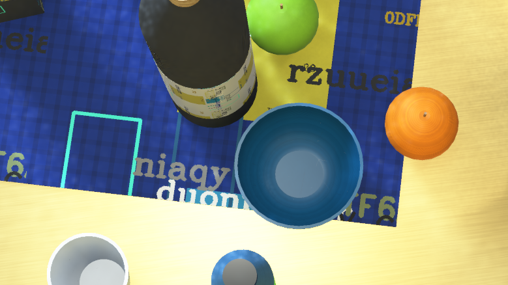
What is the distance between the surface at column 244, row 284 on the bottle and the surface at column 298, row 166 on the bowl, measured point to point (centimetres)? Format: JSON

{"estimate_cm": 19.2}

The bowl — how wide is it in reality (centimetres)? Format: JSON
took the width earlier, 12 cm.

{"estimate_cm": 12}

